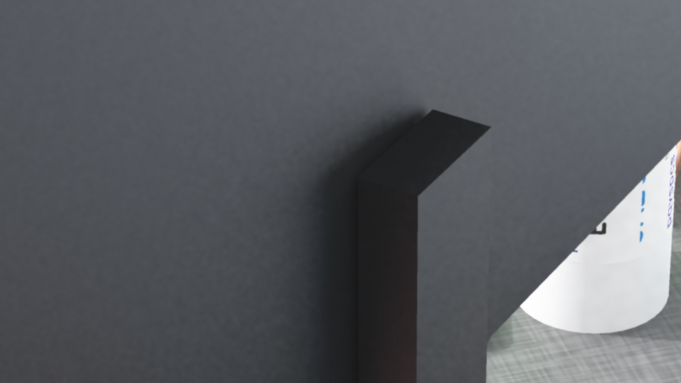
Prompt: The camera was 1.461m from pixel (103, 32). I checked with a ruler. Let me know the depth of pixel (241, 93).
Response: Approximately 1.584m

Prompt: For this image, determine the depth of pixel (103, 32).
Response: 1.461m

